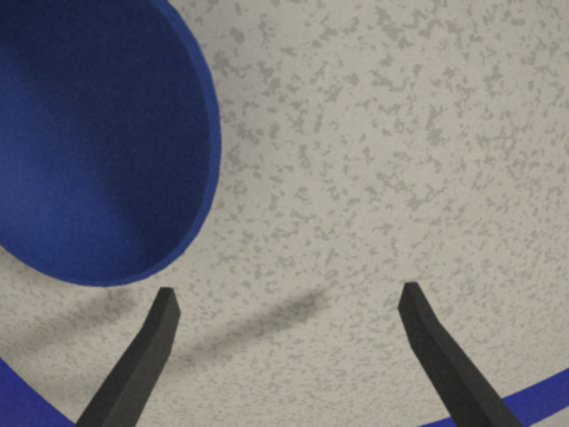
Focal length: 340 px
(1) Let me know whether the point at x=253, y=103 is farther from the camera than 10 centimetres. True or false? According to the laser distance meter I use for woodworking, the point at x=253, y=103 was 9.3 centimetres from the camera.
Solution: false
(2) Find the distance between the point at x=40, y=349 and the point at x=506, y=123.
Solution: 25.9 centimetres
